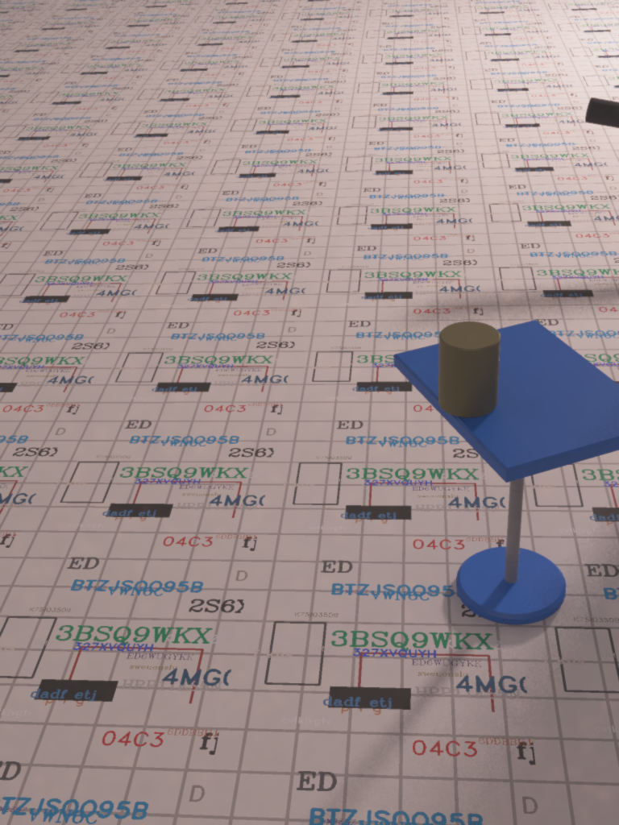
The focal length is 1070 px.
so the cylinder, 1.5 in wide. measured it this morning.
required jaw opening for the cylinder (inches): 1.5
